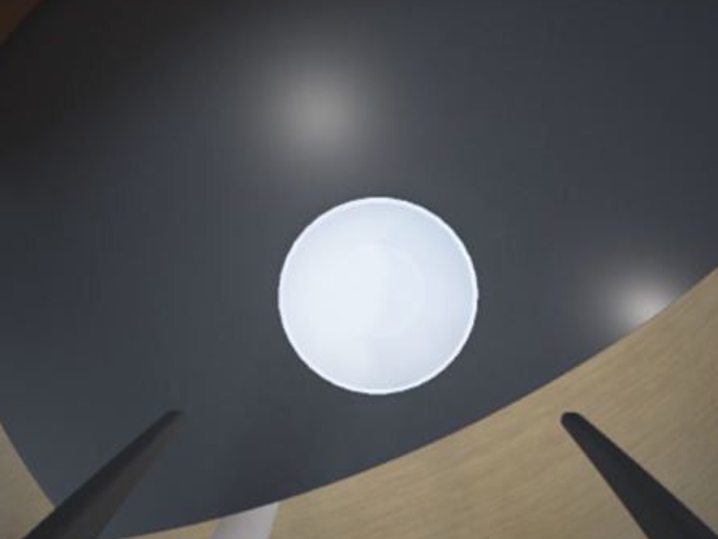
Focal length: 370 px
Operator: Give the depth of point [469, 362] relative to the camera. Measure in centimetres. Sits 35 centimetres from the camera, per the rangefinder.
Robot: 35 centimetres
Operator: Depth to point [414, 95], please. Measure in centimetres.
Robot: 32.7 centimetres
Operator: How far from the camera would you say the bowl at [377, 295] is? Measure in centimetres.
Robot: 34.1 centimetres
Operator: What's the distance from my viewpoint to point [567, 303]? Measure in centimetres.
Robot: 34.1 centimetres
